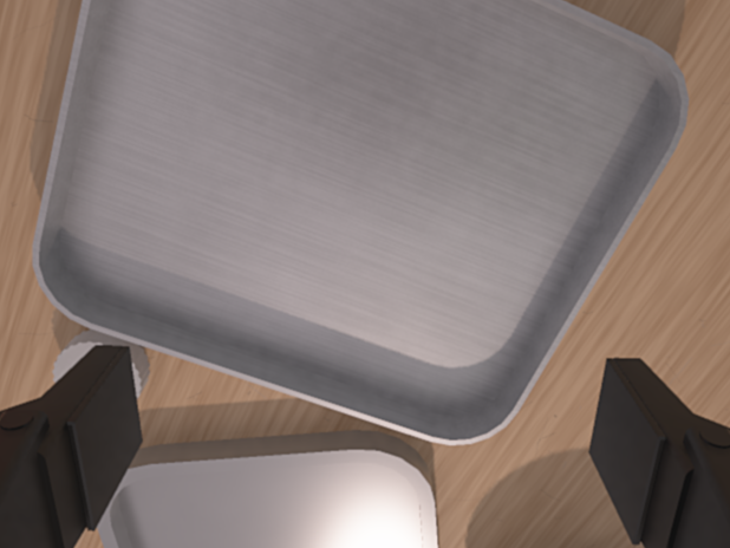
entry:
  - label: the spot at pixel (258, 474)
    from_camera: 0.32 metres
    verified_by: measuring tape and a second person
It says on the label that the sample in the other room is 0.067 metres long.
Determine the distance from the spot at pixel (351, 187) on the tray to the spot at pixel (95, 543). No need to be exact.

About 0.24 metres

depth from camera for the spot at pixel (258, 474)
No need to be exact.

0.32 metres

